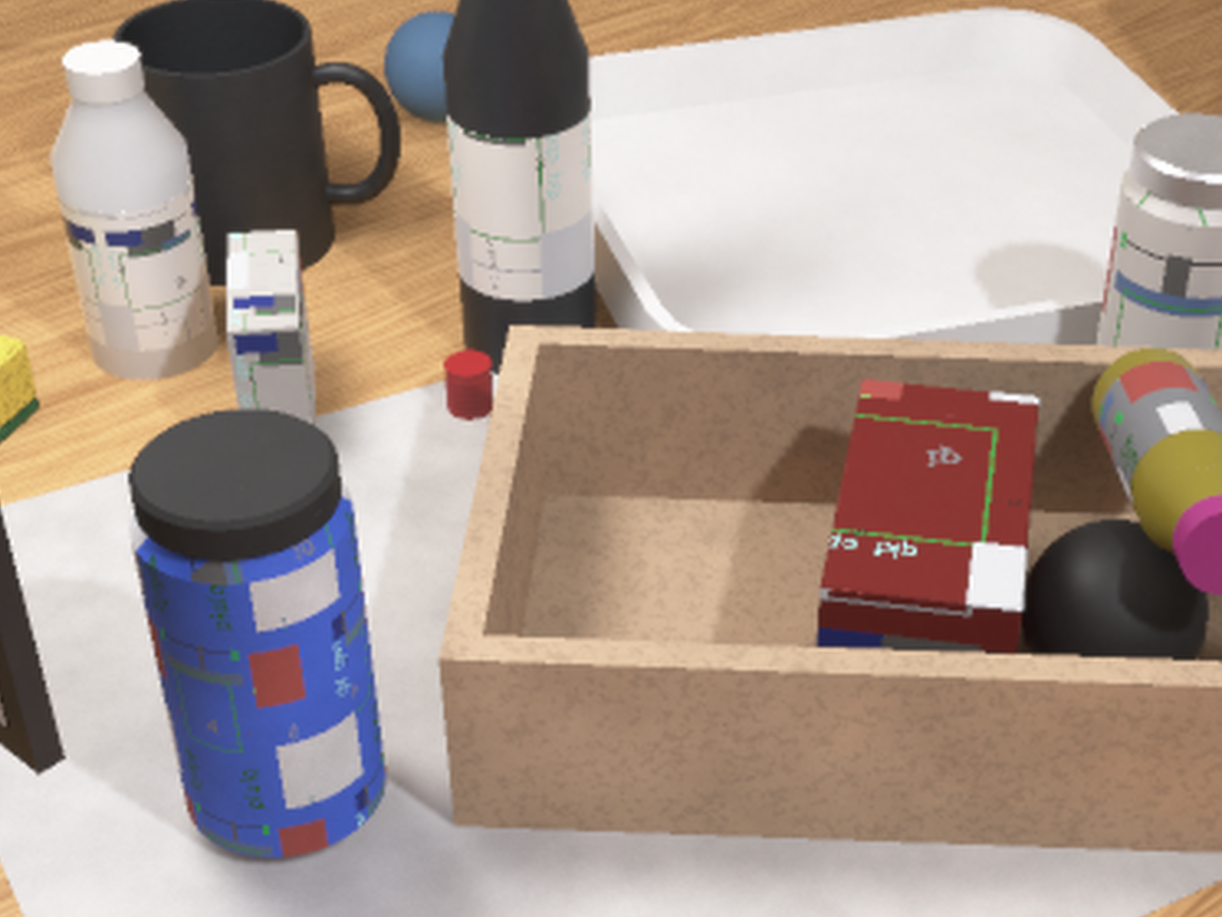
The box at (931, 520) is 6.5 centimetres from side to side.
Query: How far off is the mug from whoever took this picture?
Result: ~93.1 centimetres
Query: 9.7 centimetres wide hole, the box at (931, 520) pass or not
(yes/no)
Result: yes
